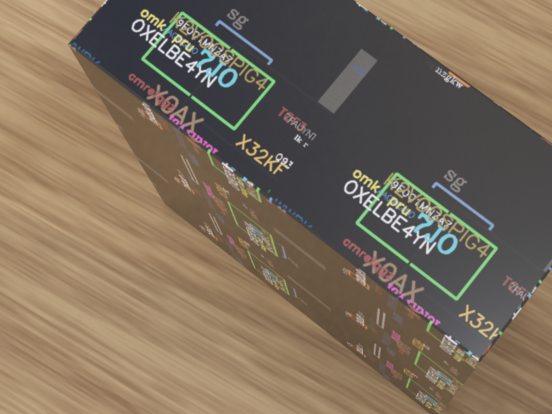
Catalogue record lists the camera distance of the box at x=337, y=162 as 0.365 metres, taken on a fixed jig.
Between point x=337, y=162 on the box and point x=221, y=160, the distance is 0.033 metres.
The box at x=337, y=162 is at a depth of 0.365 metres.
